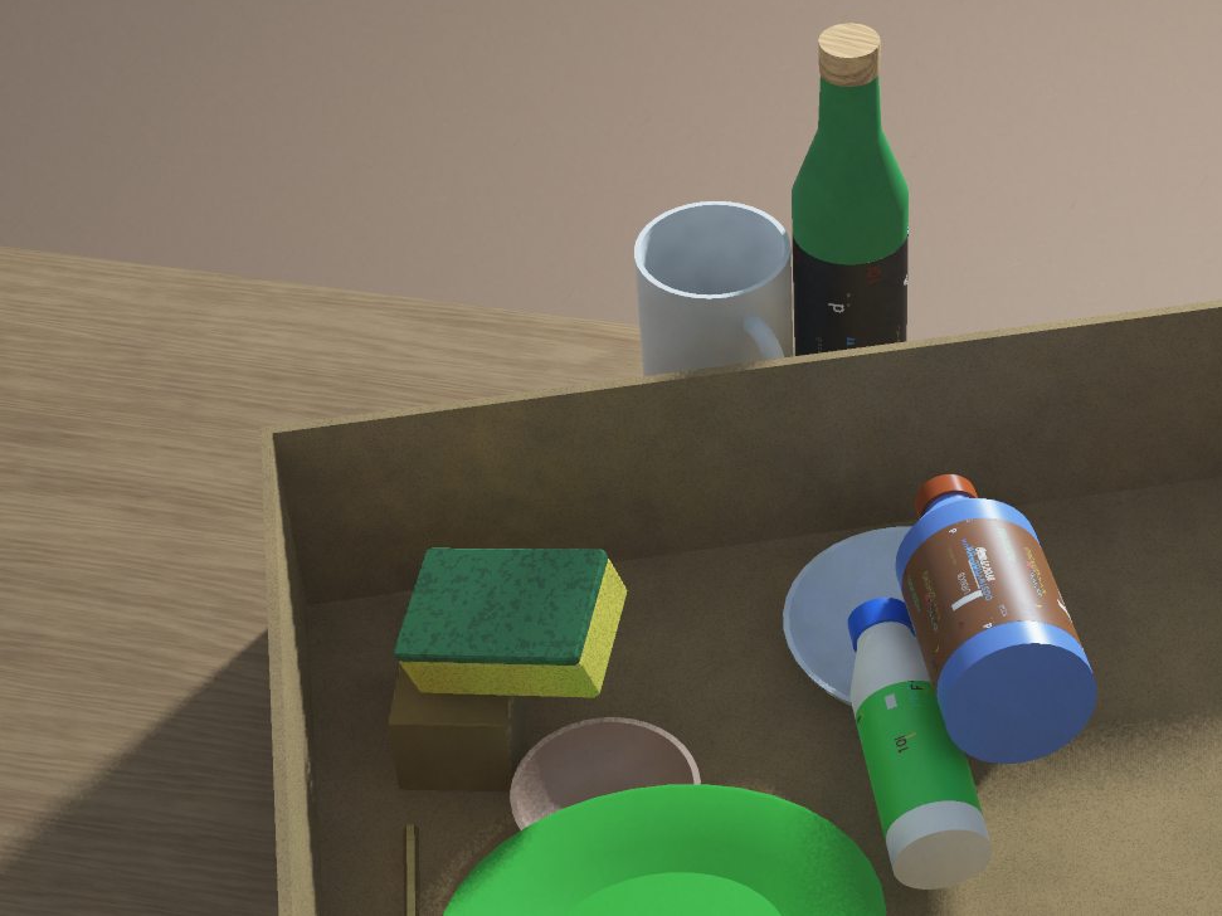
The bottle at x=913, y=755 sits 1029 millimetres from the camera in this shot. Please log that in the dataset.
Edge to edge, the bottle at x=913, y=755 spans 35 millimetres.
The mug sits 1266 millimetres from the camera.
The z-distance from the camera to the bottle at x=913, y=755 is 1029 millimetres.
